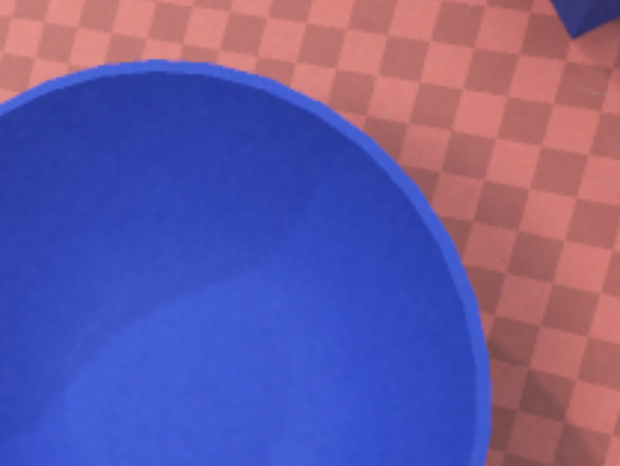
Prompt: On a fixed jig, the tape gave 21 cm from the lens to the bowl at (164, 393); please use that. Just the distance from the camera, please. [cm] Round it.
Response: 21

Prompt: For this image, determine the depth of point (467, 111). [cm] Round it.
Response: 22

